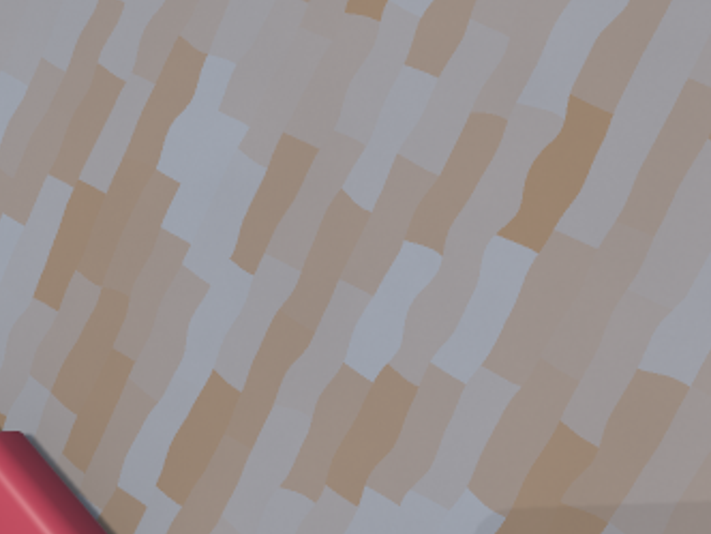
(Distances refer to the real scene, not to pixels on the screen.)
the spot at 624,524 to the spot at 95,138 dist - 13 cm
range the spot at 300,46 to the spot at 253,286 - 5 cm
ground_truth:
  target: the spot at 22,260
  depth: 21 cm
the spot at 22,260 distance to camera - 21 cm
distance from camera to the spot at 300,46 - 19 cm
